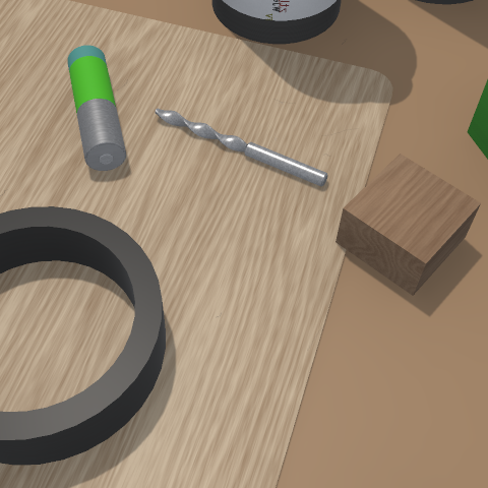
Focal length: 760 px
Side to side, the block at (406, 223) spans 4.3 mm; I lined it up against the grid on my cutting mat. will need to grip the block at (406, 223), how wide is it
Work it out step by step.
4.3 mm can't be right, so I'll go by the picture.
Depth ≈ 30.4 cm
Edge pixels: (362, 190), (451, 252)
Size in the image = √((451 - 362)² + (252 - 190)²) = 108 px
Actual size = depth × size in the image / focal length = 30.4 × 108 / 760 = 4.3 cm
